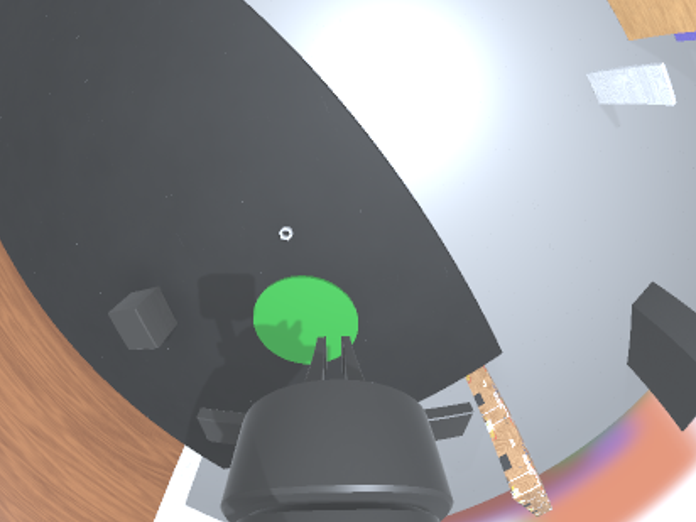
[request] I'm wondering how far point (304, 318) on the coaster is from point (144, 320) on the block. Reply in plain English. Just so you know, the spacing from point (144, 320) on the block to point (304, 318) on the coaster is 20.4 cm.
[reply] 20.4 cm
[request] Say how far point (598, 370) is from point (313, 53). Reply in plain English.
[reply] It comes to 391.7 cm.
